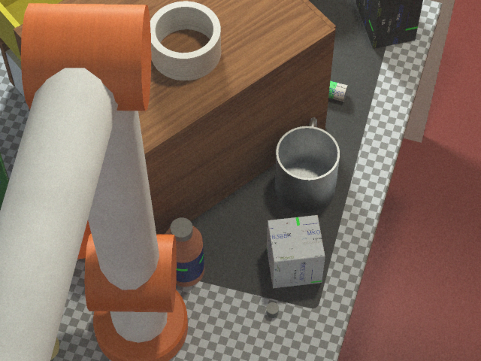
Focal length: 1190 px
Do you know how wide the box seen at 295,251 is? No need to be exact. 8 centimetres
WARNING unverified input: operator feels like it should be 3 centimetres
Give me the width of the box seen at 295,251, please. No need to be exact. 8 centimetres
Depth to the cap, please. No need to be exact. 165 centimetres
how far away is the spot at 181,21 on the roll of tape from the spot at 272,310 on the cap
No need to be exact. 42 centimetres
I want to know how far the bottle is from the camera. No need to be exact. 161 centimetres
